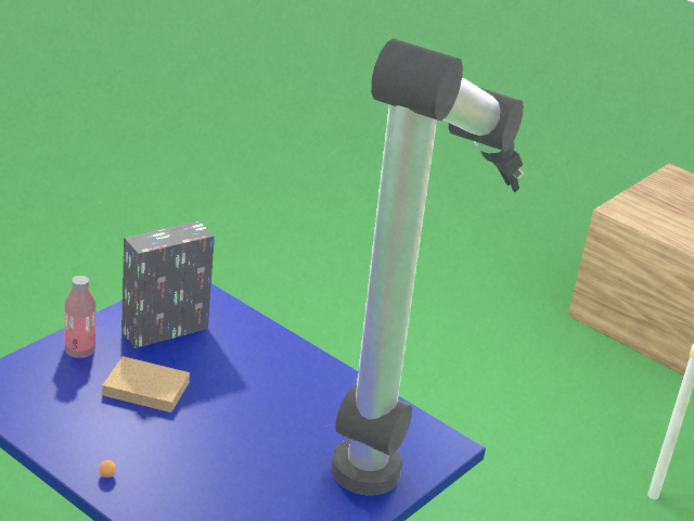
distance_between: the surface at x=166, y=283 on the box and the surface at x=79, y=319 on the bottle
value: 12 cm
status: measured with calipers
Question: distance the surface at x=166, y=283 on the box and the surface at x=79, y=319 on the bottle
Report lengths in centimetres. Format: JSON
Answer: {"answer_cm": 12}

